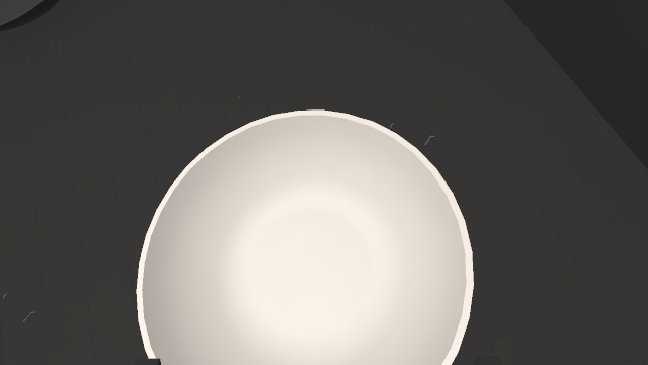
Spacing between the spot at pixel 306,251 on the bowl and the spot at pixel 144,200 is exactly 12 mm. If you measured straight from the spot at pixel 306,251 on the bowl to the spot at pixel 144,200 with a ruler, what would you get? It looks closer to 11.6 centimetres, so I'd double-check that 12 mm.
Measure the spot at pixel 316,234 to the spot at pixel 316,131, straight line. 5.8 centimetres.
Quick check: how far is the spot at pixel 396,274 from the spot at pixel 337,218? 4.5 centimetres.
